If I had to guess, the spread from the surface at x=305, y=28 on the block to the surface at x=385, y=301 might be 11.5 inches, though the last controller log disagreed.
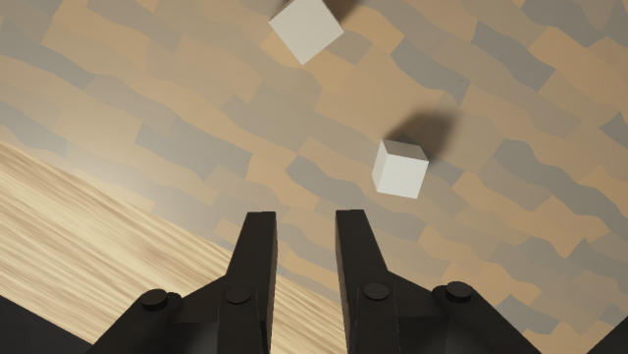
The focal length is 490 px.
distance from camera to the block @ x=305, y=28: 12.4 inches
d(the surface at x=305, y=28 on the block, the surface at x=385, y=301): 10.2 inches
